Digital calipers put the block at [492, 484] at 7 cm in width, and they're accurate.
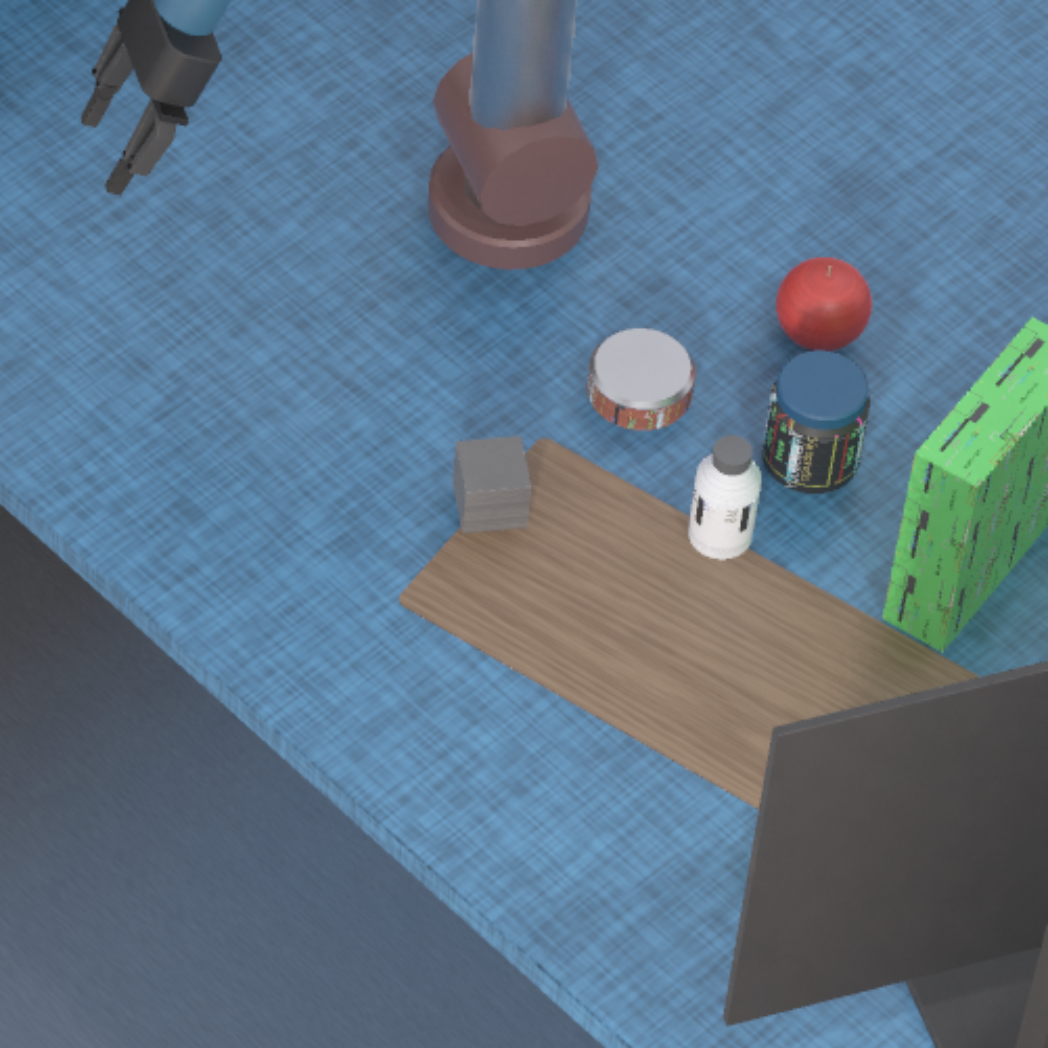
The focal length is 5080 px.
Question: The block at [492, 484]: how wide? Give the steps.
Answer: Actual size = 7.0 cm, as given
No estimate is needed, so the answer is 7.0 cm.
